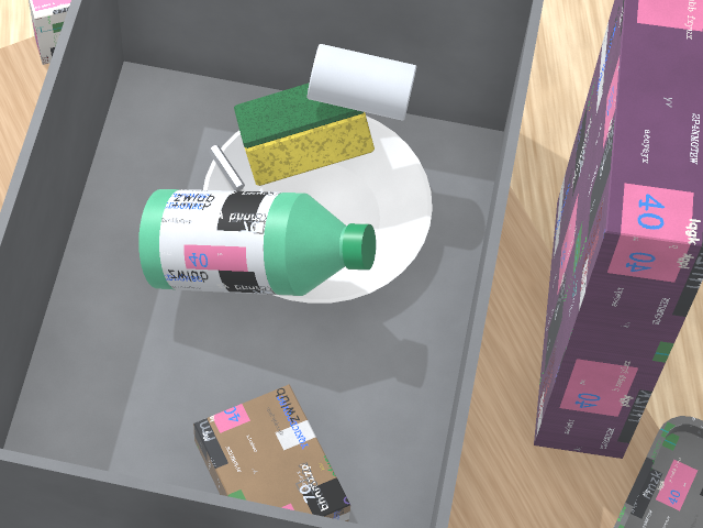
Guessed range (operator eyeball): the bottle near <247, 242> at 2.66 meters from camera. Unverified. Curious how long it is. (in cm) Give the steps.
Distance ≈ 121.9 cm
Edges: (138, 238), (374, 246)
Size in the image = √((374 − 138)² + (246 − 238)²) = 236 px
Focal length ≈ 1860 px
Actual size = distance × size in the image / focal length = 121.9 × 236 / 1860 = 15.5 cm
